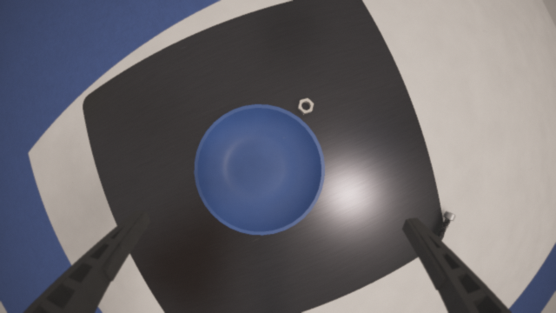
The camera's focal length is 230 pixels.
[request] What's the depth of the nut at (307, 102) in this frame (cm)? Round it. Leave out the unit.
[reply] 21
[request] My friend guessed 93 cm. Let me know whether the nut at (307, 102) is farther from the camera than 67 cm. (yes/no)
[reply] no
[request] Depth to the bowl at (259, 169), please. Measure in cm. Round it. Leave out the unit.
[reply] 21
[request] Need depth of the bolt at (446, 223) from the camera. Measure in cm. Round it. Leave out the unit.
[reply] 22
